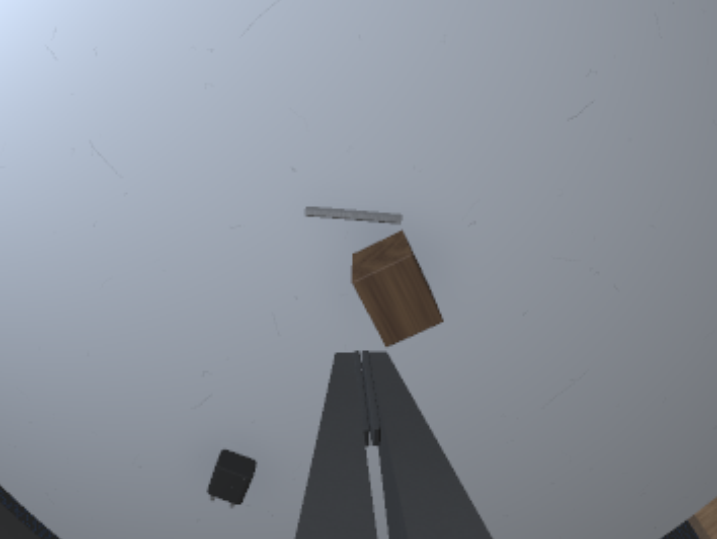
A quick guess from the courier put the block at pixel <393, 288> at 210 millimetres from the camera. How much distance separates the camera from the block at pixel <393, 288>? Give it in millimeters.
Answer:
~272 millimetres
